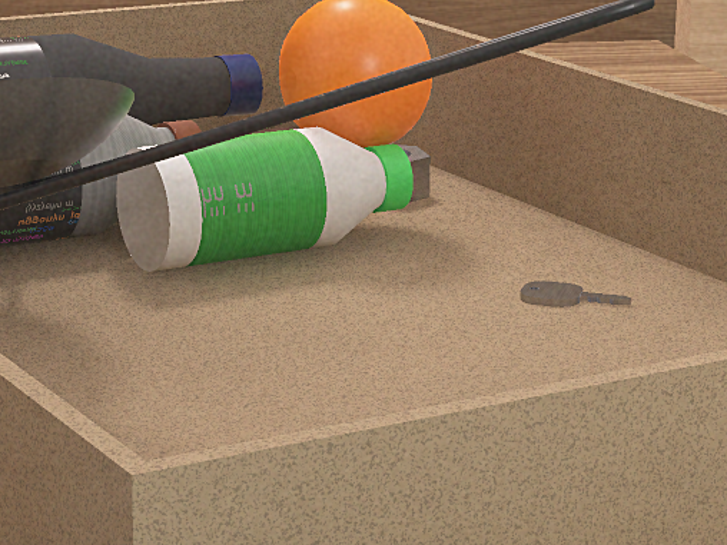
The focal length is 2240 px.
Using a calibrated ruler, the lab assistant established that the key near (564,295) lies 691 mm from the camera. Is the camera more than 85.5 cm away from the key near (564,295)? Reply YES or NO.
NO

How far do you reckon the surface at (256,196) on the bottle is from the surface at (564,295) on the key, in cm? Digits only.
10.3

